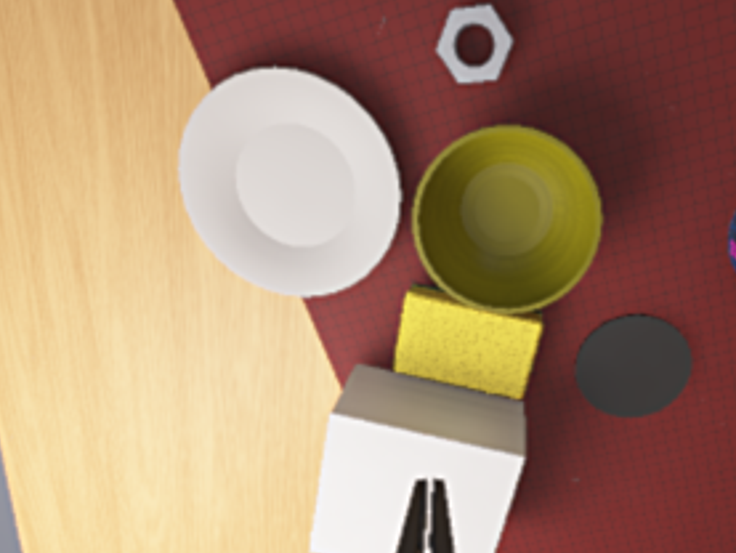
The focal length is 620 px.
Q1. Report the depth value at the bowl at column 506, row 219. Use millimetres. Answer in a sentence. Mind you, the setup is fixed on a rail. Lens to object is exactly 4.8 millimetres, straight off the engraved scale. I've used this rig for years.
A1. 4.8 millimetres can't be right. It looks like about 418 millimetres.

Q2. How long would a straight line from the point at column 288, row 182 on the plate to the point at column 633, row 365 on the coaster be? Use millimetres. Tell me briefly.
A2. roughly 278 millimetres

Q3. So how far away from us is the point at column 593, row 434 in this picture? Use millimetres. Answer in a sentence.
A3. Its depth is about 456 millimetres.

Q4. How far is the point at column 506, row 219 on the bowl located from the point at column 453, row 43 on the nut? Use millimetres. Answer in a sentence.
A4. They're about 113 millimetres apart.

